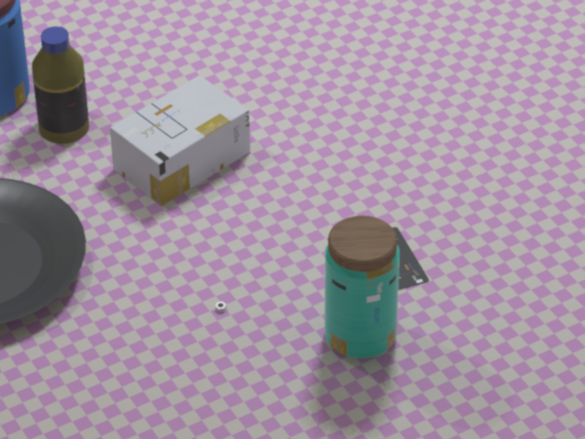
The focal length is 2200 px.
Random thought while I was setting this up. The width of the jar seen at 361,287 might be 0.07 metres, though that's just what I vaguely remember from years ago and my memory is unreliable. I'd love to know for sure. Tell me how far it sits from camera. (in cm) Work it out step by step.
Physical size ≈ 6.9 cm
Edges: (325, 286), (398, 287)
Size in pixels = √((398 − 325)² + (287 − 286)²) = 73 px
Distance = focal length × physical size ÷ size in pixels = 2200 × 6.9 ÷ 73 = 207.9 cm
